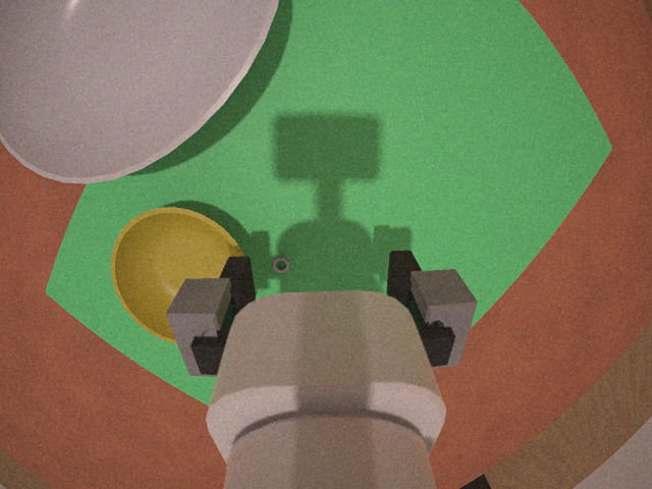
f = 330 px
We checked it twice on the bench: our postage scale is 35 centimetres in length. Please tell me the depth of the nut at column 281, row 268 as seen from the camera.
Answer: 20.8 centimetres
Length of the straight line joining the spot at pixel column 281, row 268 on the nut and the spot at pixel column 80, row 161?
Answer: 13.7 centimetres
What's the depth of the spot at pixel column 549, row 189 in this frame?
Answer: 20.9 centimetres
